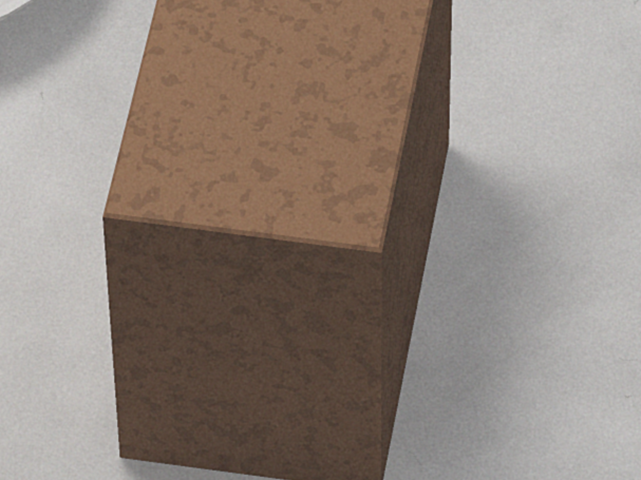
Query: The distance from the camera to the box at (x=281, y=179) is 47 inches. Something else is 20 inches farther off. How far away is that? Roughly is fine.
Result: 67 inches
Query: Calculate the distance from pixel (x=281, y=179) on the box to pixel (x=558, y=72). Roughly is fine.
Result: 7 inches
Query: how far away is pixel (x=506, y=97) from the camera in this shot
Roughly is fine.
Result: 53 inches
